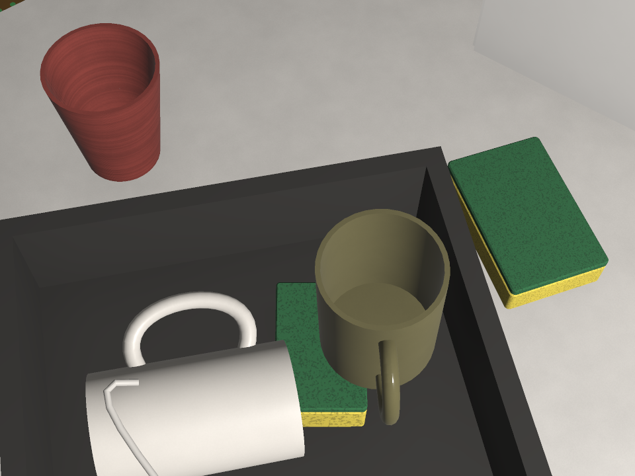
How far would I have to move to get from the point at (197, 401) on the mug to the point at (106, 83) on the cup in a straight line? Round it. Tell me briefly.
The distance is about 11 inches.
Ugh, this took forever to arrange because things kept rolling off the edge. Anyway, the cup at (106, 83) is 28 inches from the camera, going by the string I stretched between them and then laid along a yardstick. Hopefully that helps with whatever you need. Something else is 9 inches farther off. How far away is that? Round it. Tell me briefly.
That comes to 37 inches.
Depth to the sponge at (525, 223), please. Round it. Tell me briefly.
27 inches from the camera.
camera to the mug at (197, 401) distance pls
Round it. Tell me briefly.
The depth is 21 inches.
